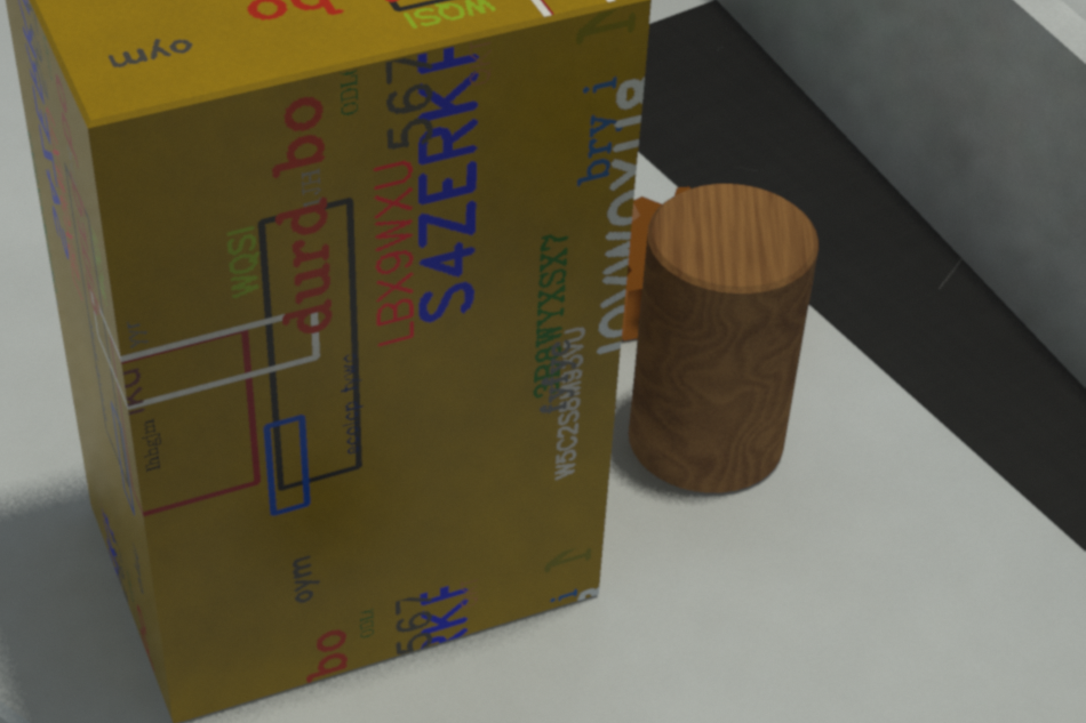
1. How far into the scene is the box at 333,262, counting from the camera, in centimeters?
35.4 cm.
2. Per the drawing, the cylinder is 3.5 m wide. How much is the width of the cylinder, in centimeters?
Roughly 3.5 cm. The 3.5 m figure must have the wrong number or unit.
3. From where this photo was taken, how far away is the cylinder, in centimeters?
43.4 cm.
